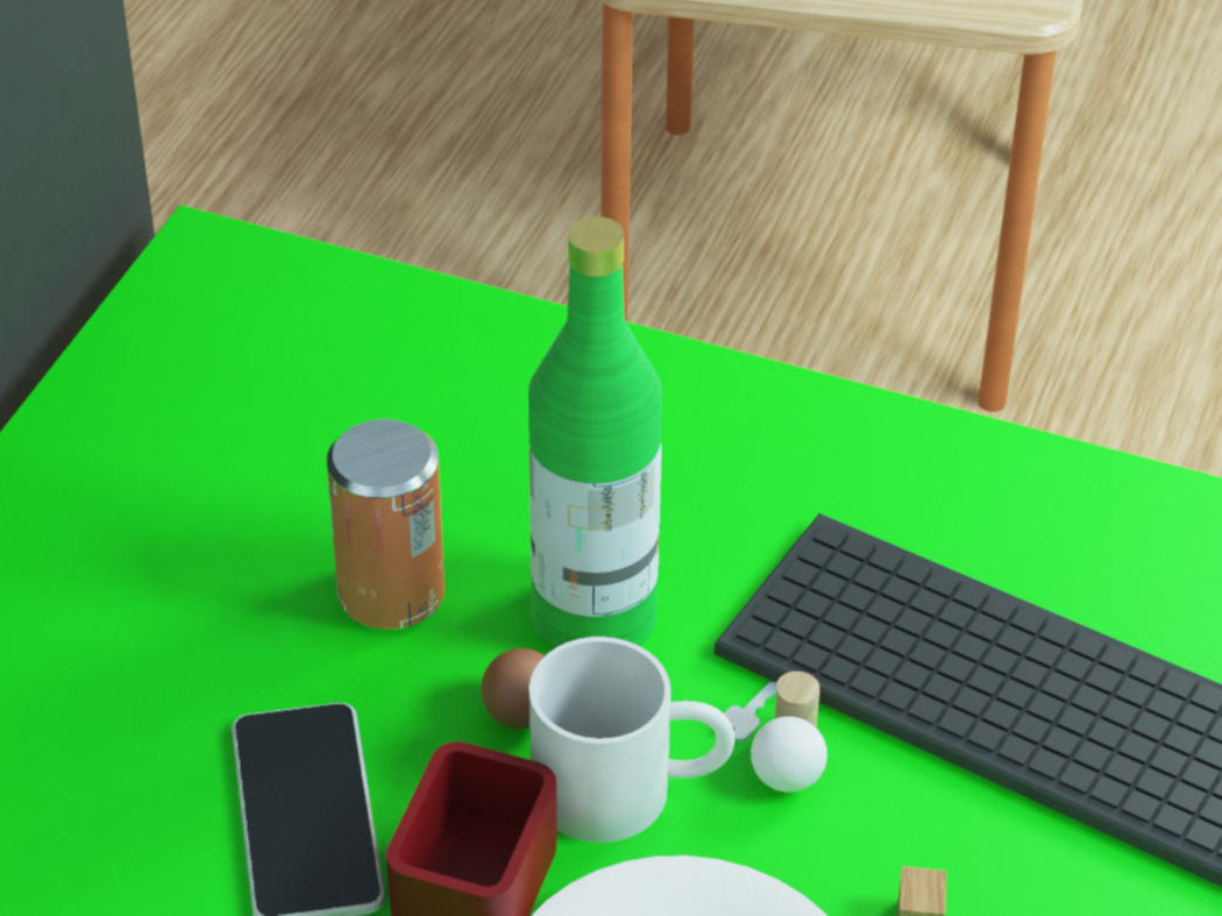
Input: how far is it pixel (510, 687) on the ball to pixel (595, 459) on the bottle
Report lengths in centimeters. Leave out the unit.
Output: 15
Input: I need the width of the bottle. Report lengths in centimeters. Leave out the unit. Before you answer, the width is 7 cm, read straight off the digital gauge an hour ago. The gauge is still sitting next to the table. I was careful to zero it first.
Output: 7
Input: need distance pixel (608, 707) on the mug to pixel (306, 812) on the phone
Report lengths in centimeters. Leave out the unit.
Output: 17
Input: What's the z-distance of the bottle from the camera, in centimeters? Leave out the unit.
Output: 150
